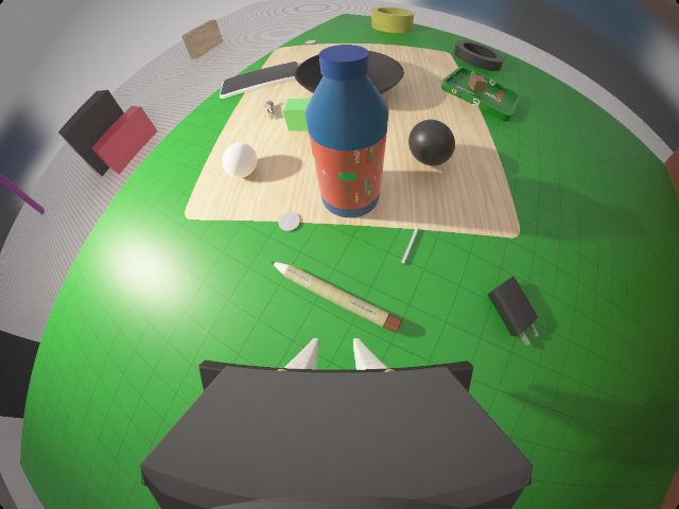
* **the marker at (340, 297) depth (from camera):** 0.205 m.
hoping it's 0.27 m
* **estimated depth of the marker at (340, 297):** 0.205 m.
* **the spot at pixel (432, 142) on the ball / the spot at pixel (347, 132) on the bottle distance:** 0.119 m.
